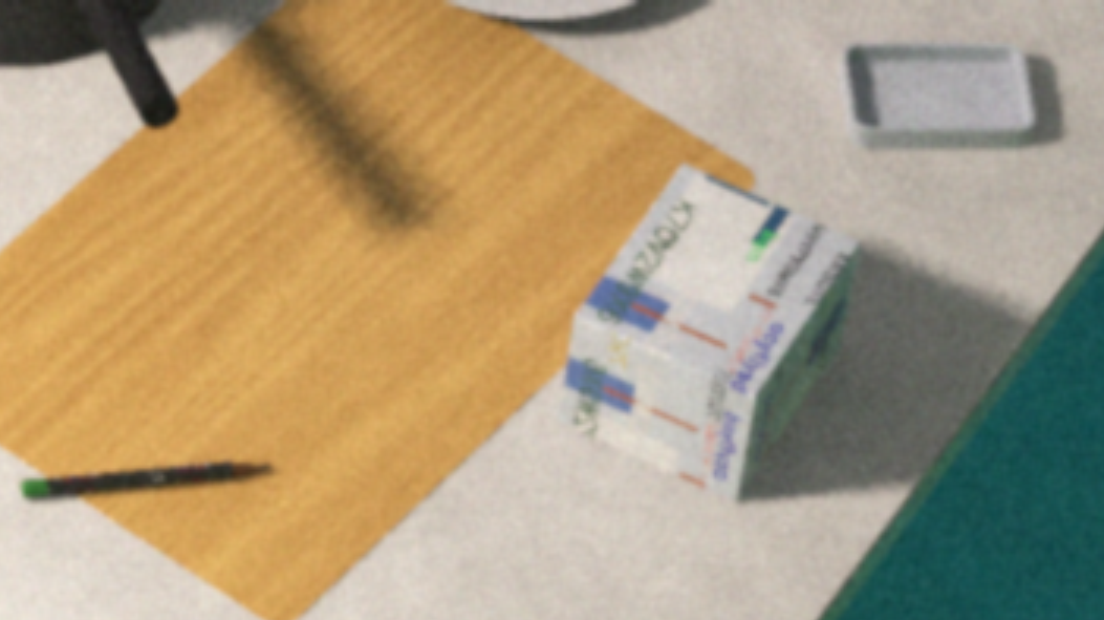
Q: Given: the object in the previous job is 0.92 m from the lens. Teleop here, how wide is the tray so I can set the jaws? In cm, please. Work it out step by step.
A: Depth ≈ 381.0 cm
Opposite edges: (840, 93), (1029, 97)
Apparent size = √((1029 - 840)² + (97 - 93)²) = 189 px
Focal length ≈ 6740 px
Physical size = depth × apparent size / focal length = 381.0 × 189 / 6740 = 10.7 cm
